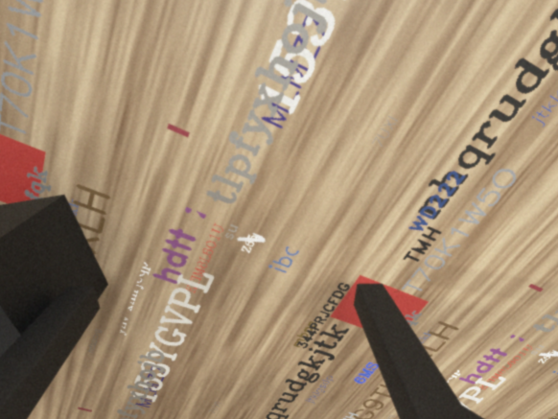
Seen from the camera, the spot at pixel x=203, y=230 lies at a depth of 0.11 m.
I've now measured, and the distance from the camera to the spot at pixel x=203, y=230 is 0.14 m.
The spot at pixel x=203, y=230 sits 0.14 m from the camera.
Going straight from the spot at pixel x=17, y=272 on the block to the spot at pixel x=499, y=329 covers 0.23 m.
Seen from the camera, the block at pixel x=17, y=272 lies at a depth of 0.1 m.
